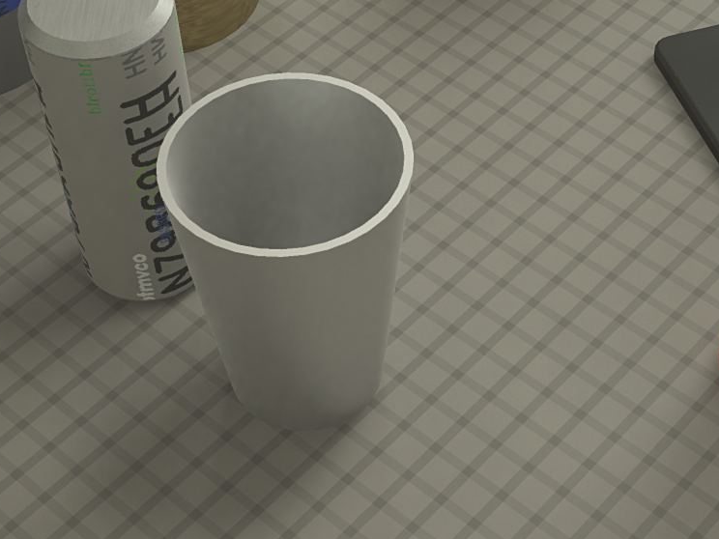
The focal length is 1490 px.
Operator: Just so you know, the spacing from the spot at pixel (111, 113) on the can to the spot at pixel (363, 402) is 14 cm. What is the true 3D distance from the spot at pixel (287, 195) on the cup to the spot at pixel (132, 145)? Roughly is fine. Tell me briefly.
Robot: 6 cm
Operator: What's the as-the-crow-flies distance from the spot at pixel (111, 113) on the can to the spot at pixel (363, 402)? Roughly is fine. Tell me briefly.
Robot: According to the information above, 14 cm.
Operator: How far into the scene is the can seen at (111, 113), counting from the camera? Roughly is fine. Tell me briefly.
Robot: Depth: 51 cm.
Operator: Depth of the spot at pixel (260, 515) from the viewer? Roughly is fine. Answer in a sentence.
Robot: The depth is 53 cm.
